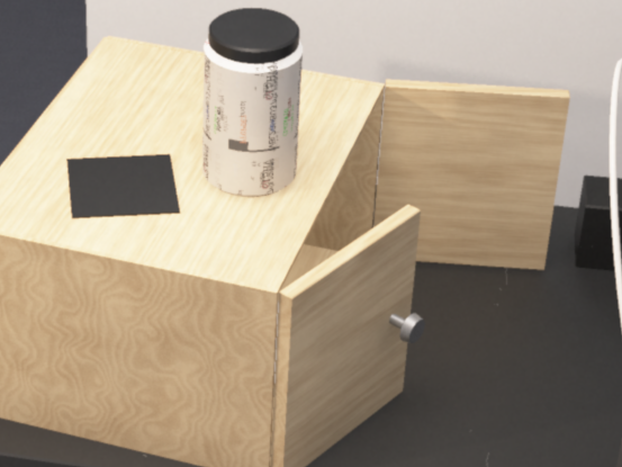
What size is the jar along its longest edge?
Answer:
close to 0.17 m
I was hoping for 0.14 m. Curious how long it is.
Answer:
That's around 0.17 m.
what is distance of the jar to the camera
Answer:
I'd estimate 1.57 m.
